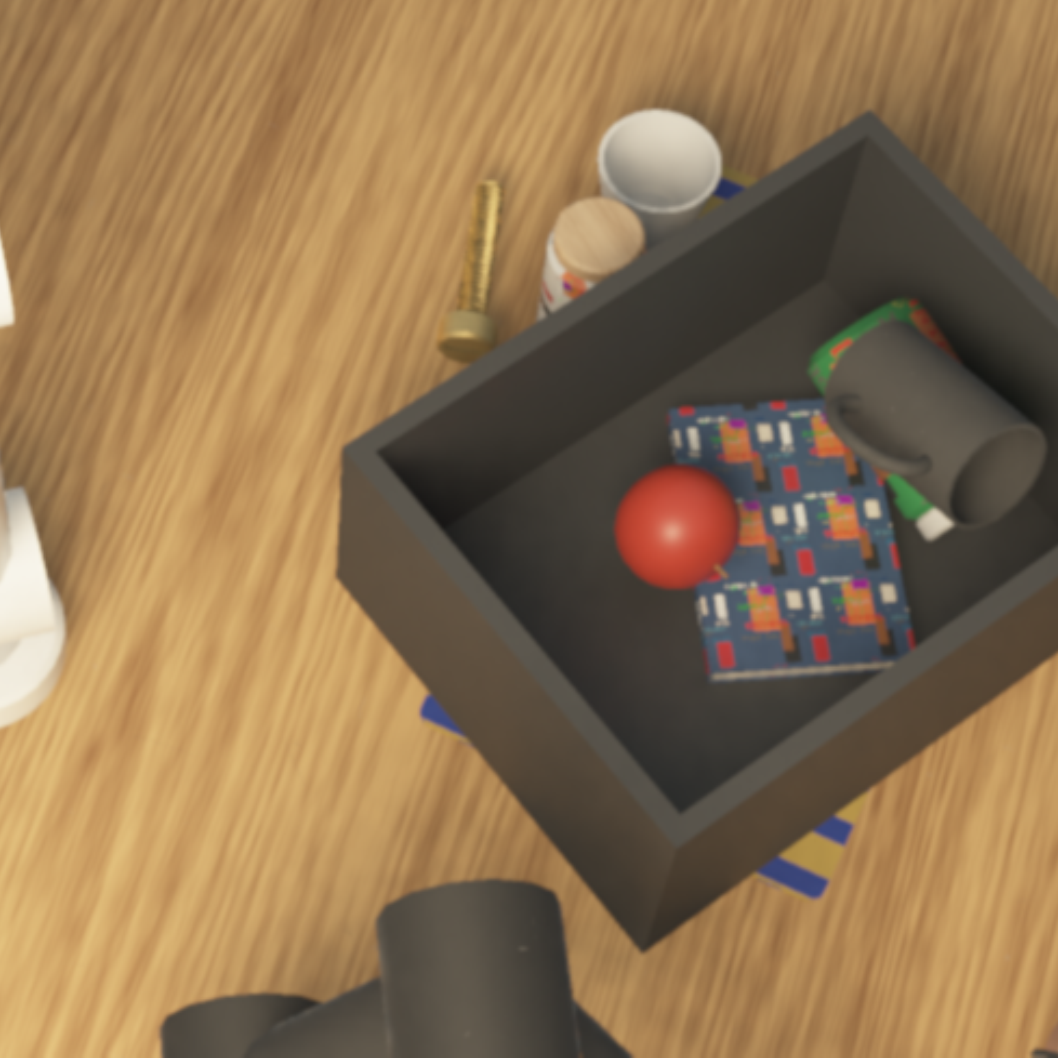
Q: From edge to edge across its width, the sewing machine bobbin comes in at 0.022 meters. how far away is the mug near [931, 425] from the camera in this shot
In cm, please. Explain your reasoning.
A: Real size ~ 13.2 cm
Endpoints: (841, 354), (1018, 501)
Size in the image = sqrt((1018 - 841)**2 + (501 - 354)**2) = 230 px
Focal length ~ 3050 px
Depth = focal length * real size / size in the image = 3050 * 13.2 / 230 = 175.0 cm
